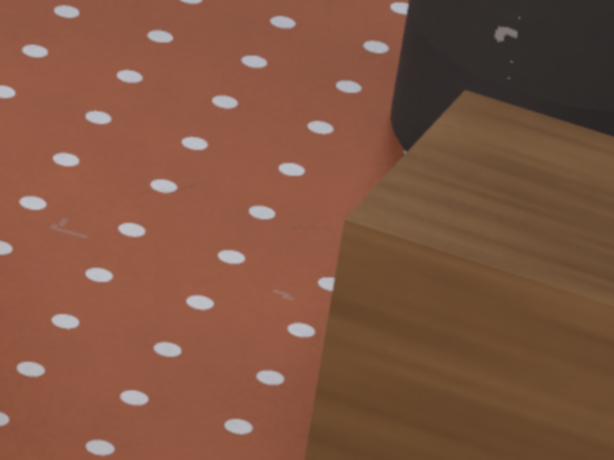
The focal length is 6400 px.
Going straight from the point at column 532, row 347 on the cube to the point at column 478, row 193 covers 2 cm.
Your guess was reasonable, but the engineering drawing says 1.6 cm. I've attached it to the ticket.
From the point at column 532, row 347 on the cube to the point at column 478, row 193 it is 1.6 cm.
